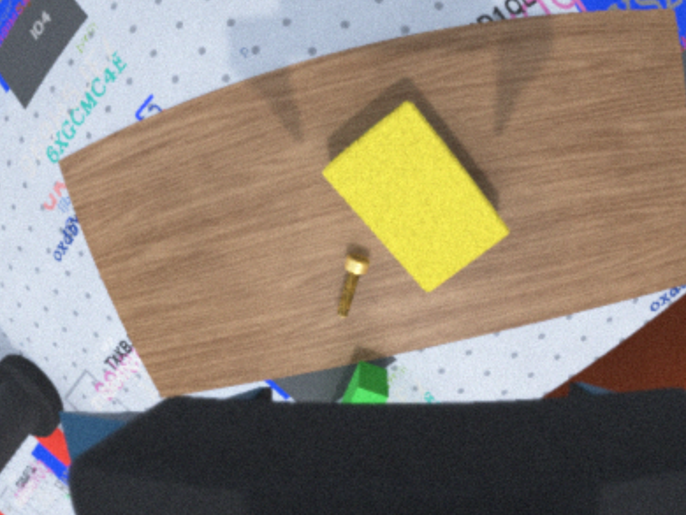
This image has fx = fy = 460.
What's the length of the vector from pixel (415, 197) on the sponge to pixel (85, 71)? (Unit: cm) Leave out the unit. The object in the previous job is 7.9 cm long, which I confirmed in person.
24.8
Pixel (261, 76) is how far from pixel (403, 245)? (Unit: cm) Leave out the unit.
13.6
